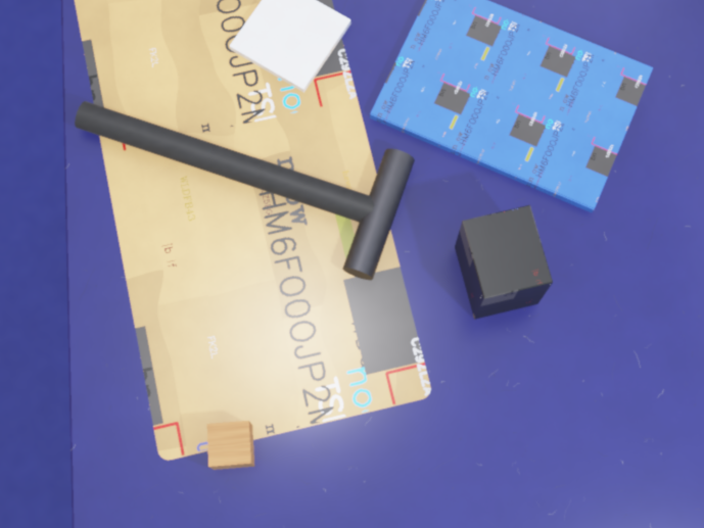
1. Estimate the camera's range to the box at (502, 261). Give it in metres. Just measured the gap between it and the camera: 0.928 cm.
Roughly 0.928 m. The 0.928 cm figure must have the wrong number or unit.
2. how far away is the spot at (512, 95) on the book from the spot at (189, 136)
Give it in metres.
About 0.282 m
